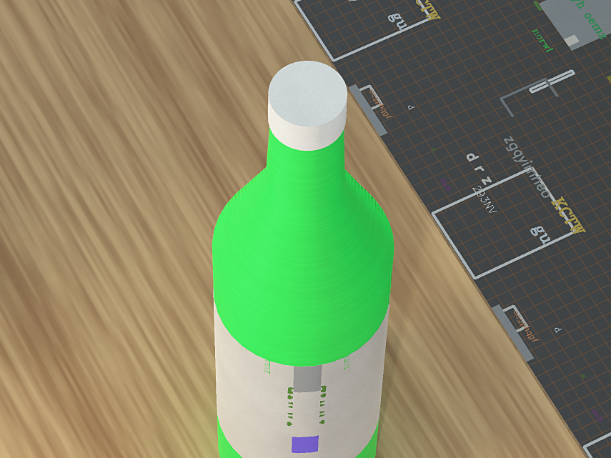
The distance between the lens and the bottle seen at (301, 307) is 106.7 cm.
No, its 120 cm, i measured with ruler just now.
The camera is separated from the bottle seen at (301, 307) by 120 cm.
